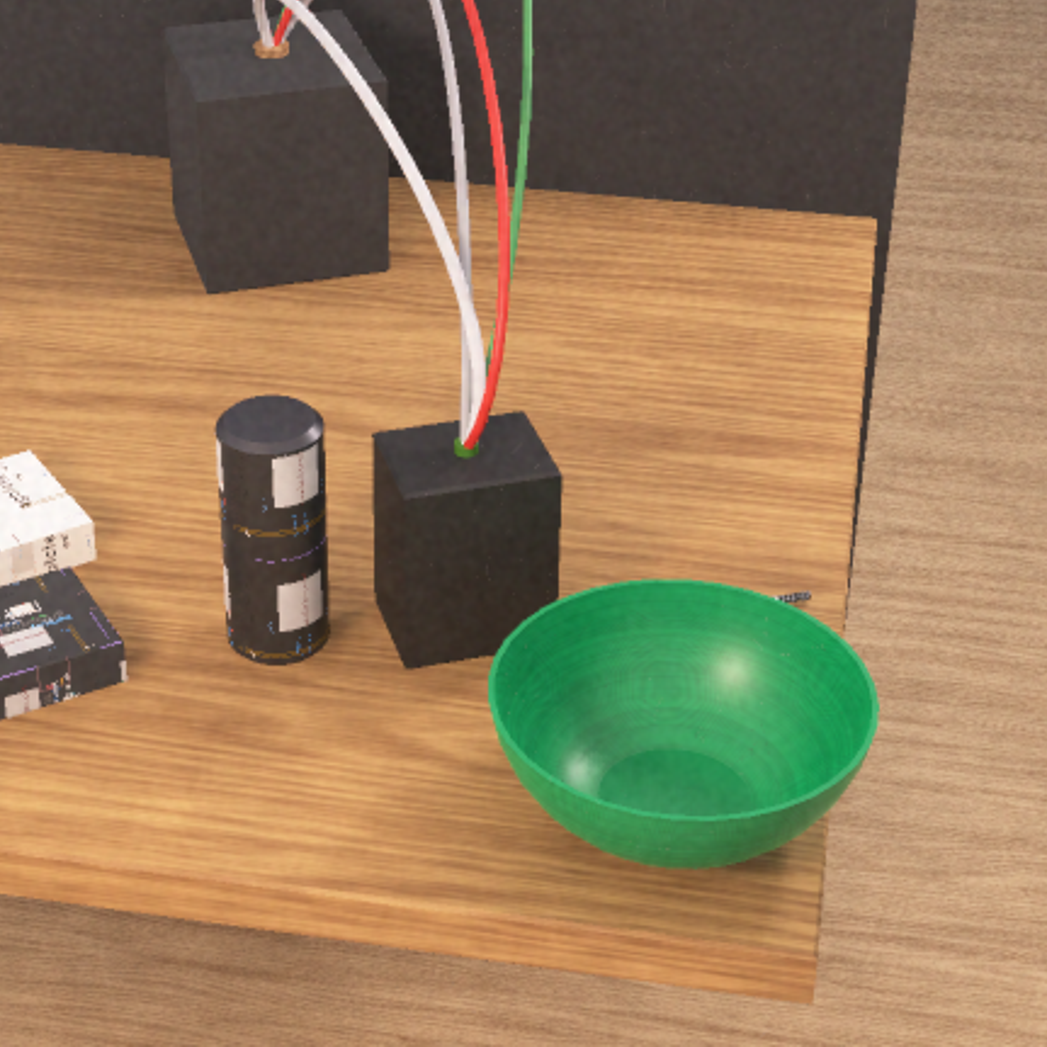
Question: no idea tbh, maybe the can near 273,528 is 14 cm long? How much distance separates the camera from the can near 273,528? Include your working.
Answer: Real span: about 13.9 cm
Edge pixels: (269, 396), (277, 663)
Span in pixels = sqrt((277 - 269)^2 + (663 - 396)^2) = 267 px
Focal length: about 2400 px
Depth = focal length * real span / span in pixels = 2400 * 13.9 / 267 = 124.9 cm
